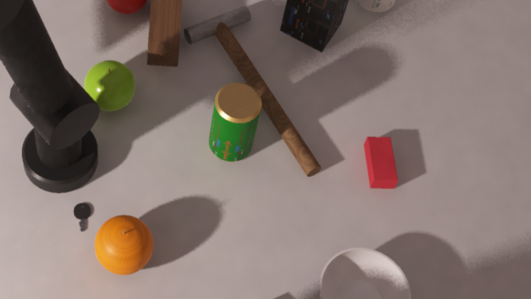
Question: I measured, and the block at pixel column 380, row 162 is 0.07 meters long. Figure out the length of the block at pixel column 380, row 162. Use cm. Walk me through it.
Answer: Real span = 7.0 cm (your figure)
There's nothing to calculate: the length is 7.0 cm.
